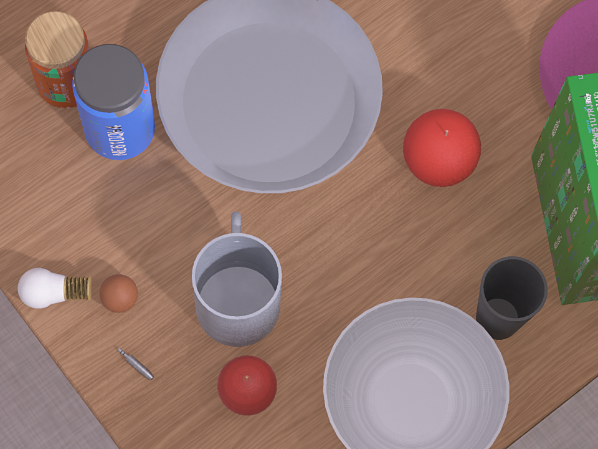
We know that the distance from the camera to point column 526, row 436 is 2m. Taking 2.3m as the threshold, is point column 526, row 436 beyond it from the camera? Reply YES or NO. NO
